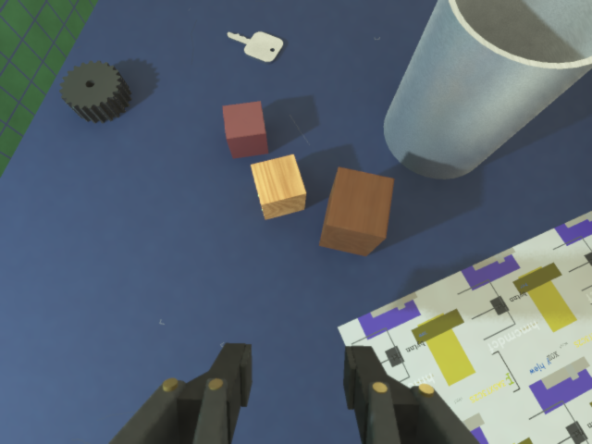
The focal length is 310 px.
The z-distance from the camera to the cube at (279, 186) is 19 cm.
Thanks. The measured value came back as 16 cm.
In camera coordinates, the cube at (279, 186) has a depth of 16 cm.
